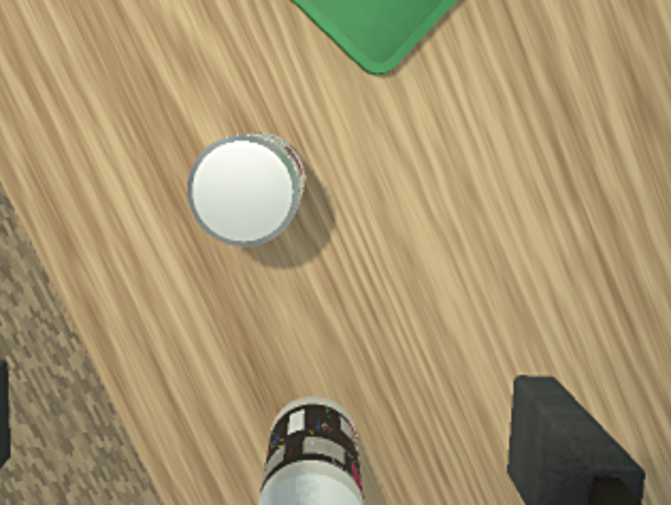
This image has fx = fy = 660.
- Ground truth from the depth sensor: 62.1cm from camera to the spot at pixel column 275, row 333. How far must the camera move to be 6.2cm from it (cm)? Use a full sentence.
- It works out to 55.9cm.
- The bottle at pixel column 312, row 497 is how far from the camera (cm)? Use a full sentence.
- Measured from the camera, the bottle at pixel column 312, row 497 is 48cm away.
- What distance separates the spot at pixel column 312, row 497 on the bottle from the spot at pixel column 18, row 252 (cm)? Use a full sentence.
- Between the spot at pixel column 312, row 497 on the bottle and the spot at pixel column 18, row 252, the distance is 136.5cm.
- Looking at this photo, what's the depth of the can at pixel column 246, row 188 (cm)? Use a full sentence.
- The depth of the can at pixel column 246, row 188 is 45cm.
